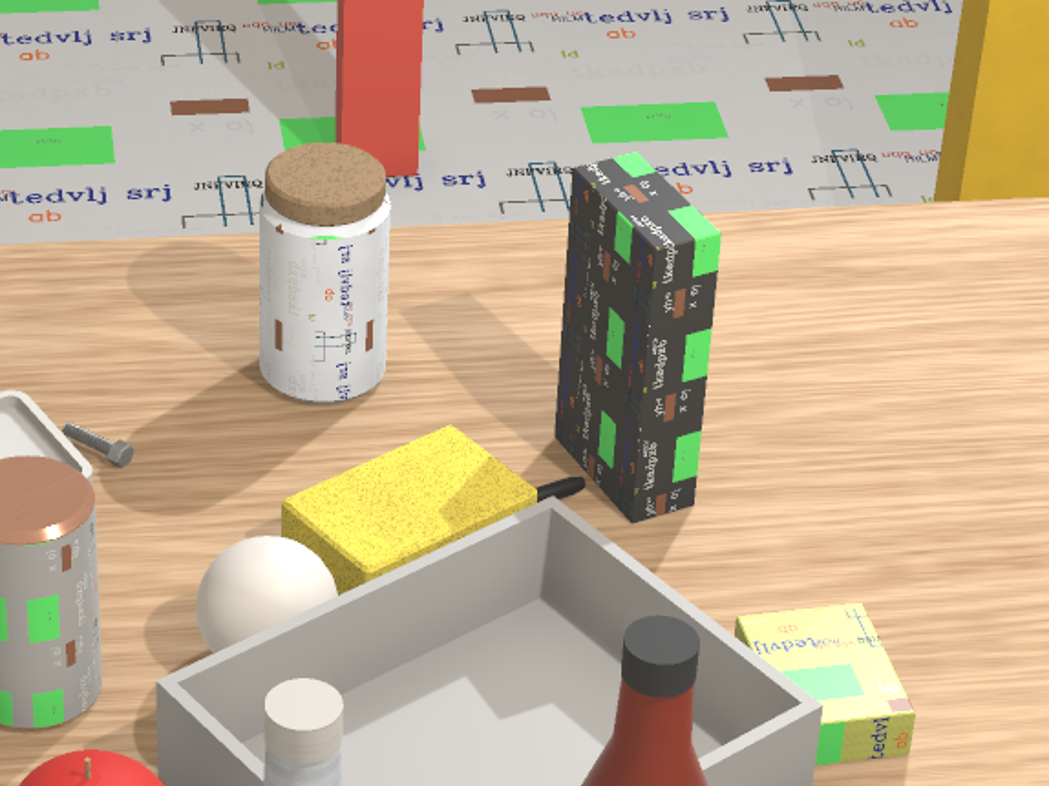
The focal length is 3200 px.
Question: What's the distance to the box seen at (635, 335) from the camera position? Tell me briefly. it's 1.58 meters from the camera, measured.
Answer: Based on your figure, 1.58 meters.

